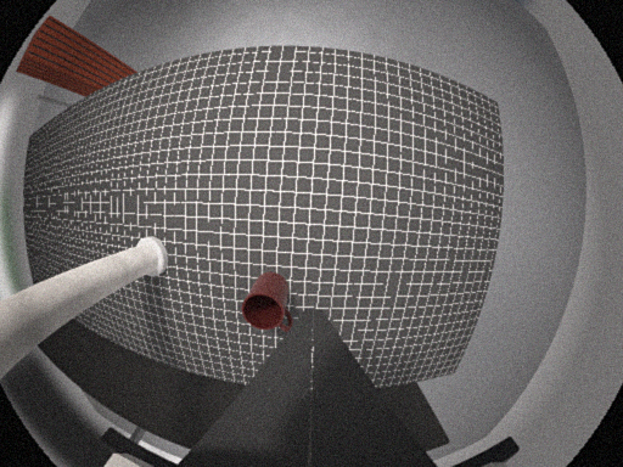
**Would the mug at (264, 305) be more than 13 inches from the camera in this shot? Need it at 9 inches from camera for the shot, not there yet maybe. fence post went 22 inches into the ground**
Yes.

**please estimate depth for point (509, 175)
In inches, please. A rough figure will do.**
49 inches.

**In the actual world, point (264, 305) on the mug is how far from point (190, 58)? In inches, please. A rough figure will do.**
23 inches.

